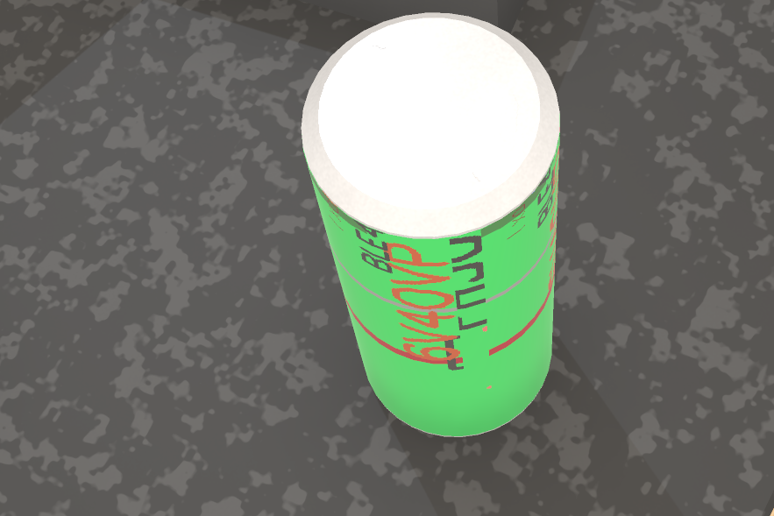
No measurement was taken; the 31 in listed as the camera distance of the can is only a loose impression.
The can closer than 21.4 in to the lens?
yes
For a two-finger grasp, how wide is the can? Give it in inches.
2 in
